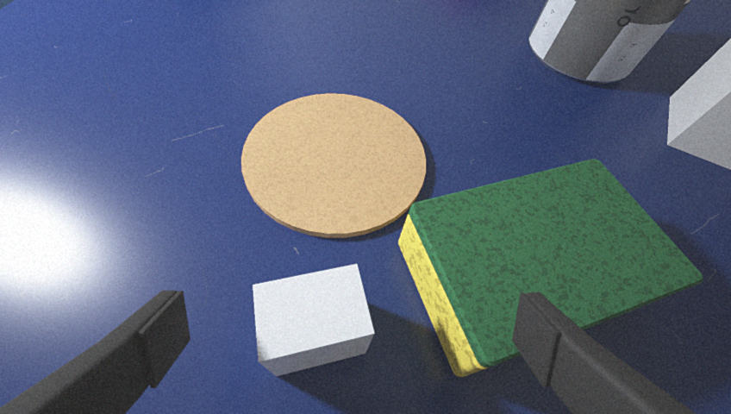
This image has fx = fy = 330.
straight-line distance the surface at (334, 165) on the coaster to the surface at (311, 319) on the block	8.8cm.
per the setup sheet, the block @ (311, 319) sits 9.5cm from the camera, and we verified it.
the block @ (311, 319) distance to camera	9.5cm.
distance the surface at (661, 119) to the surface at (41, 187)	33.7cm.
